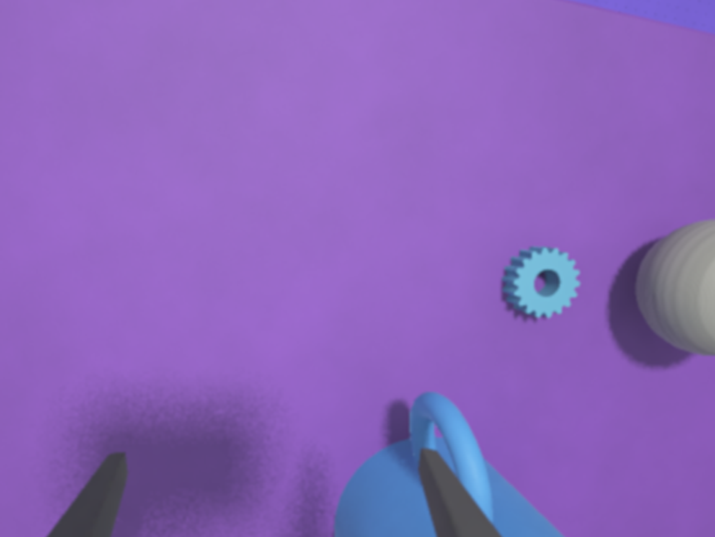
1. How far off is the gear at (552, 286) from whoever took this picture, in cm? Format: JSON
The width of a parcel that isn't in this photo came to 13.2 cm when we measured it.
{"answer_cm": 27.9}
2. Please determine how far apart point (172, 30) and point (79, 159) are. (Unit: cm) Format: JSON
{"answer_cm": 6.2}
